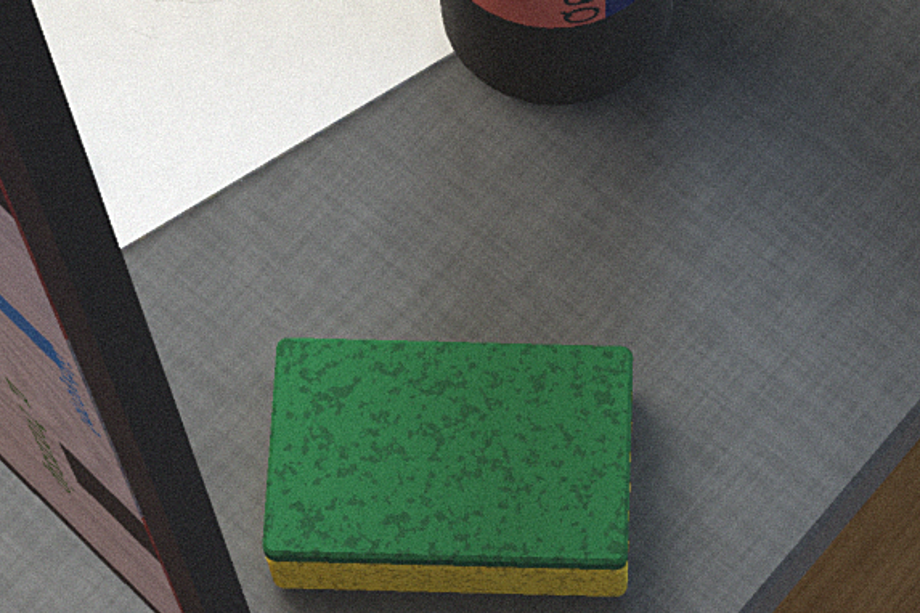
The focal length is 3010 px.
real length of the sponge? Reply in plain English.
It's 0.085 m long.
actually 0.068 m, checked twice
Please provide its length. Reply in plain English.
0.068 m.
